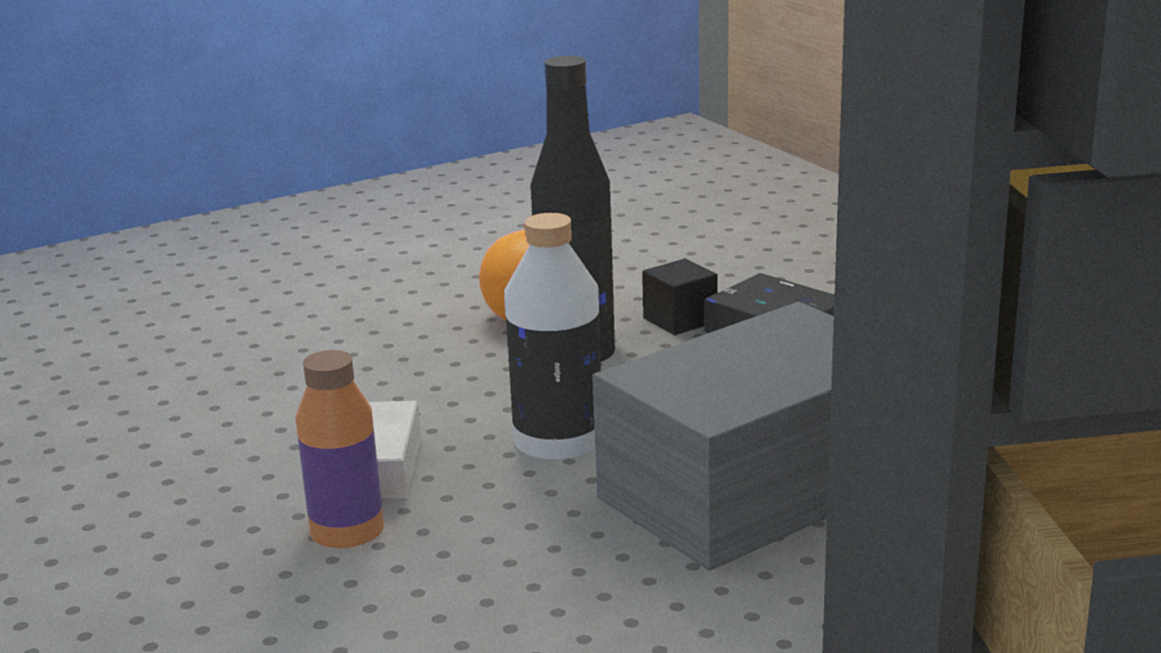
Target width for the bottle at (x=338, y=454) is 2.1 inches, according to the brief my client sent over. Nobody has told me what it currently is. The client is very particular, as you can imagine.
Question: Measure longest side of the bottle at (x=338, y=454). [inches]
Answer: 5 inches.

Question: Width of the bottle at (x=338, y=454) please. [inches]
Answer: About 1.8 inches.

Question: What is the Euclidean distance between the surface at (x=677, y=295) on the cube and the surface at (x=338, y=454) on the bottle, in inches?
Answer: Close to 14.9 inches.

